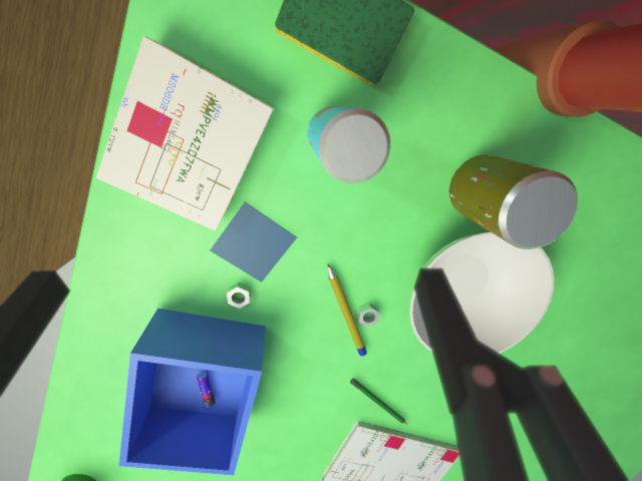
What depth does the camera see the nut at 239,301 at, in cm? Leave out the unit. 42.6
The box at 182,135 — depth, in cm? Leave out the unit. 32
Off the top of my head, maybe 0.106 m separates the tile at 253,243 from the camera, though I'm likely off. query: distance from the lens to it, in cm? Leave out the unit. 40.5
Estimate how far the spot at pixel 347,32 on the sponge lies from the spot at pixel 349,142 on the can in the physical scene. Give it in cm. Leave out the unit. 13.4
